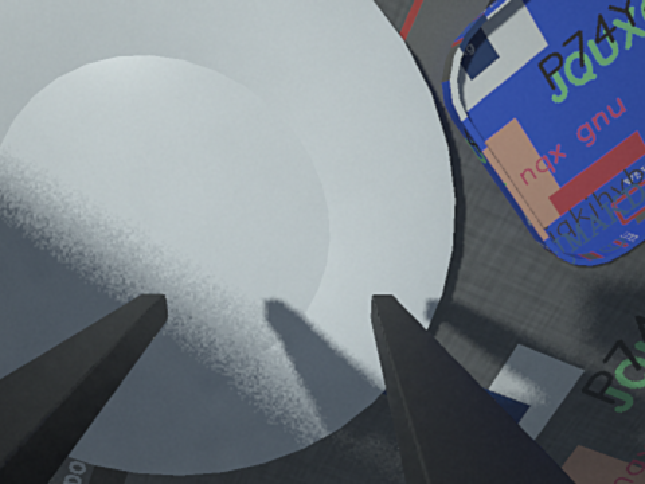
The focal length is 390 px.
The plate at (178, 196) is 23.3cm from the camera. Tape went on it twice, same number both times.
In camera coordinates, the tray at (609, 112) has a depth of 22.4cm.
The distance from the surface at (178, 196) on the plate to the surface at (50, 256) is 8.8cm.
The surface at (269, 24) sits 19.9cm from the camera.
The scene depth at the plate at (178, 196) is 23.3cm.
